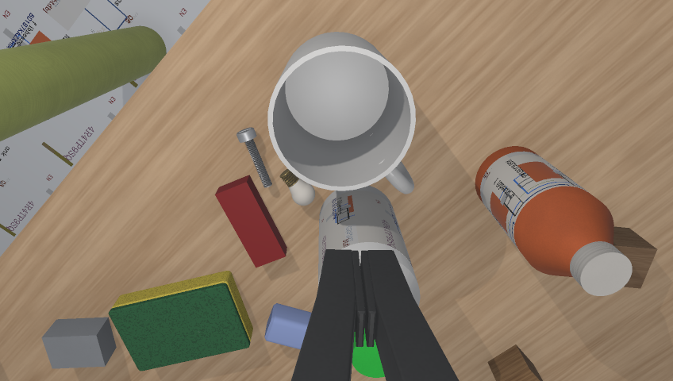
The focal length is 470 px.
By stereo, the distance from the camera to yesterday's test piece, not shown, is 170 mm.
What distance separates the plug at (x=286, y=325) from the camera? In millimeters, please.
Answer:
436 mm.
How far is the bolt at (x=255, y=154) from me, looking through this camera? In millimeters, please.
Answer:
389 mm.
